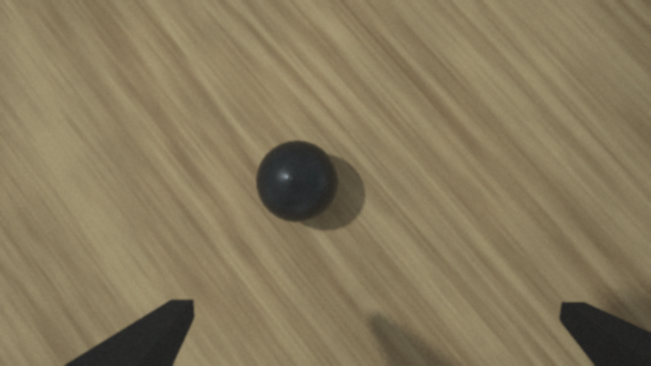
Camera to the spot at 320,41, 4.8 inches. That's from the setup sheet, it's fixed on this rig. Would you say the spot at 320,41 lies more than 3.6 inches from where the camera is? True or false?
True

